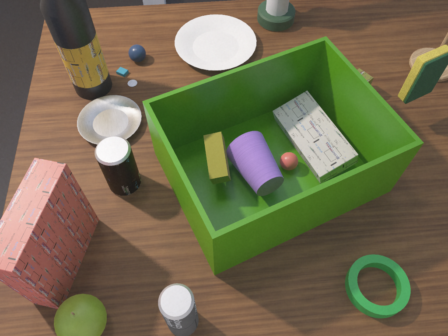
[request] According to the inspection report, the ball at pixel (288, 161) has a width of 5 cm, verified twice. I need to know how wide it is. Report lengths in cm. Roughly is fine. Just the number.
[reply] 5
